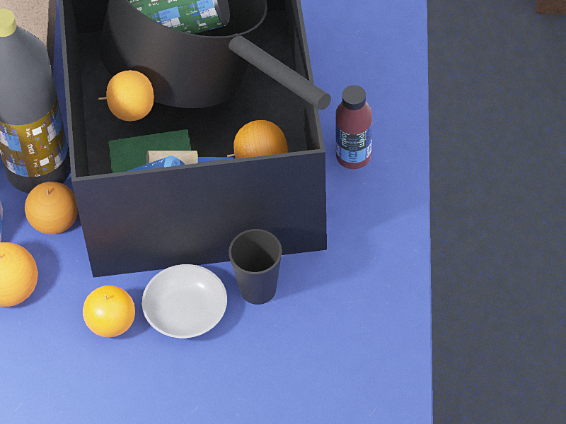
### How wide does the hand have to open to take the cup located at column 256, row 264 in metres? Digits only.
0.06

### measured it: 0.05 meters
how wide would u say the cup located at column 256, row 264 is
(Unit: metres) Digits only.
0.05

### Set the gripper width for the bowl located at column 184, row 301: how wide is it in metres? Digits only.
0.09

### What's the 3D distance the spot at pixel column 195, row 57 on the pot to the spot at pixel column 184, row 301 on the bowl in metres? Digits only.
0.27

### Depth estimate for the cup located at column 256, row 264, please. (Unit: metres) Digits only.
2.06

